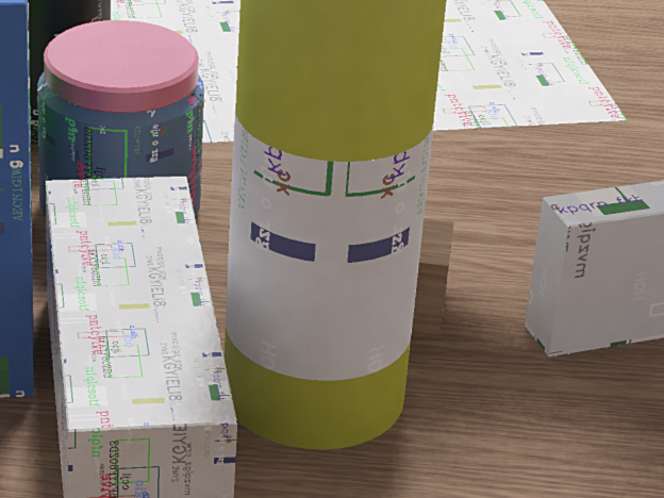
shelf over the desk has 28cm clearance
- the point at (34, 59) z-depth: 109cm
